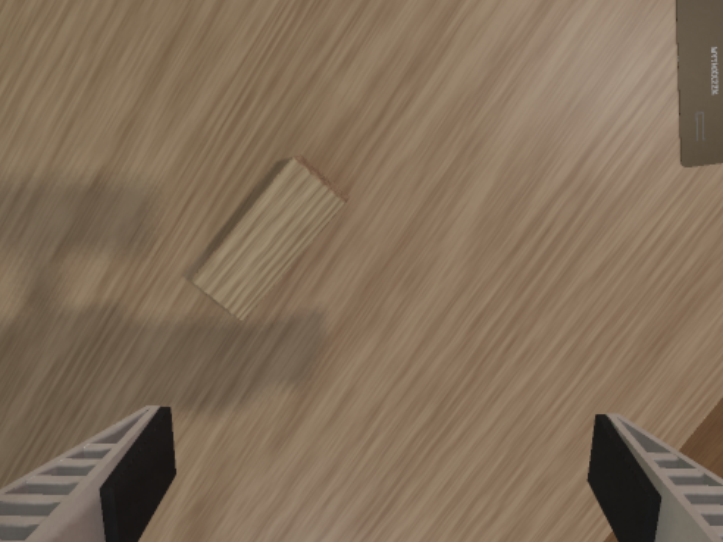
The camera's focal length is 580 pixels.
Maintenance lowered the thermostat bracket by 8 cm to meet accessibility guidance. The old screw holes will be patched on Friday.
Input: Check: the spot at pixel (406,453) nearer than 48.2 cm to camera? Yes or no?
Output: Yes.
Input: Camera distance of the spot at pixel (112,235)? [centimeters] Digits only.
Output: 30.3
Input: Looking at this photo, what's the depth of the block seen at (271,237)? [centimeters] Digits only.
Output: 27.1
